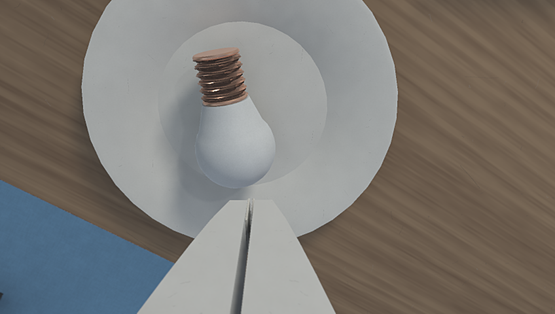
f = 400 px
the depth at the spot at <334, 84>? 23.8 cm
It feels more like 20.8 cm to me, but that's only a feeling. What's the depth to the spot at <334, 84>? 23.8 cm
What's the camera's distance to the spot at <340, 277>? 30.2 cm
